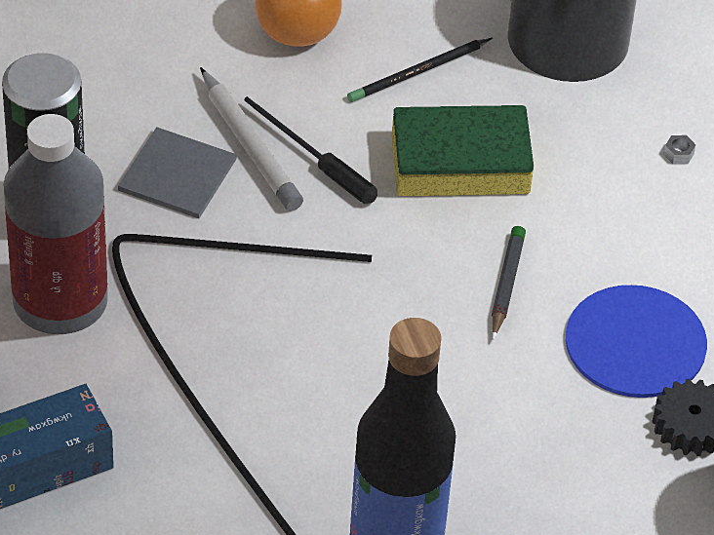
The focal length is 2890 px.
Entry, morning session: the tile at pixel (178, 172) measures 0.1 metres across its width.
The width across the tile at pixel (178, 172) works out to 0.1 metres.
